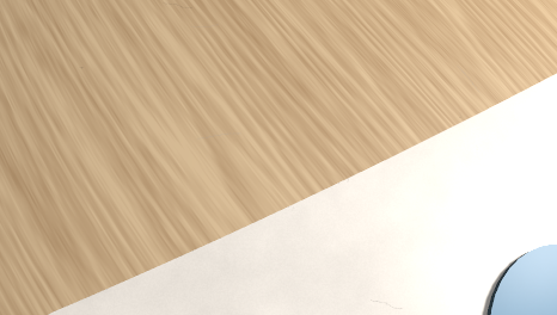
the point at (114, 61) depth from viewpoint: 260 mm
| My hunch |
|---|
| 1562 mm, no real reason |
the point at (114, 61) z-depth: 260 mm
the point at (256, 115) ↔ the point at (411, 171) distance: 83 mm
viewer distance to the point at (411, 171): 257 mm
